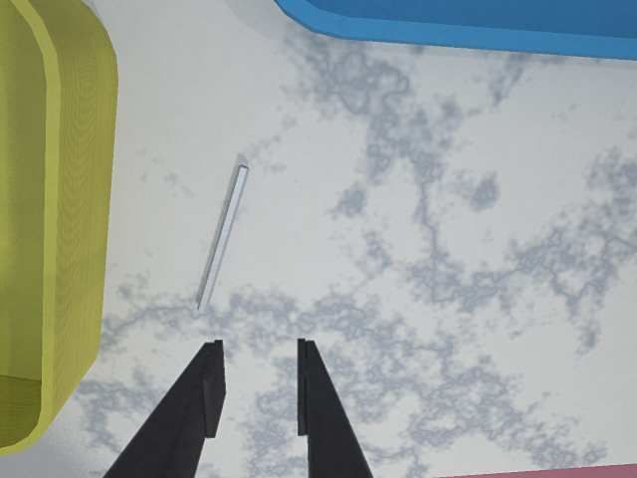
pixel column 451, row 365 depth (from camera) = 25.6 centimeters.
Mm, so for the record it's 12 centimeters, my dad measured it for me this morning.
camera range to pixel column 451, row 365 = 12 centimeters.
